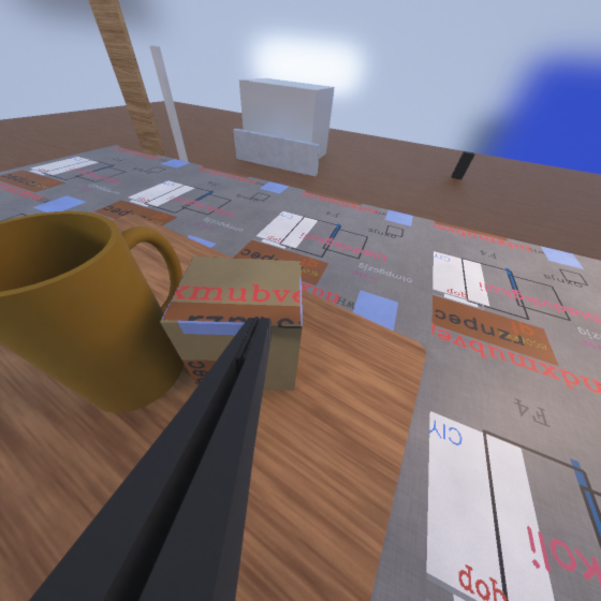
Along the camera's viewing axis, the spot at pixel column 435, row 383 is 20 centimetres out.
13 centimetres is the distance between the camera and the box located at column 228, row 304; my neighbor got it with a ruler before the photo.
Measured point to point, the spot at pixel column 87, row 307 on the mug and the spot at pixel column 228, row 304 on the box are 6 centimetres apart.
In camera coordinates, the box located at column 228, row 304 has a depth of 13 centimetres.
